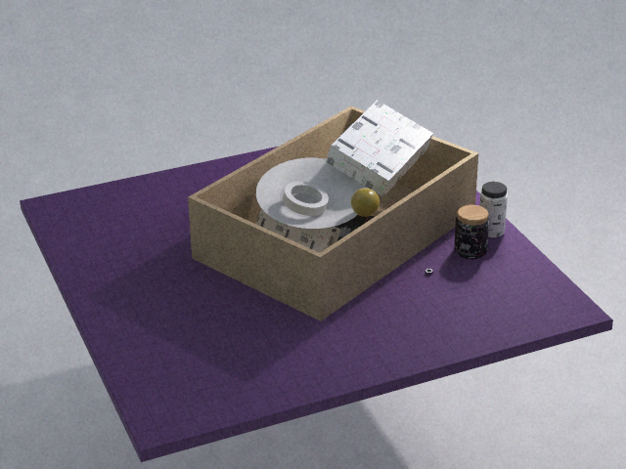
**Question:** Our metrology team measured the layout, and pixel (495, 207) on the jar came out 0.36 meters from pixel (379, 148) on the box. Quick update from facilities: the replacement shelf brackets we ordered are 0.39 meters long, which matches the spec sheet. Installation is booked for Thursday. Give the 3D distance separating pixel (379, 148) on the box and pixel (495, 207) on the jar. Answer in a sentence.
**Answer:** The Euclidean distance from pixel (379, 148) on the box to pixel (495, 207) on the jar measures 0.36 meters.

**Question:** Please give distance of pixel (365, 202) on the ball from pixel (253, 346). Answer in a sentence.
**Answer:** A straight line from pixel (365, 202) on the ball to pixel (253, 346) would be 0.51 meters long.

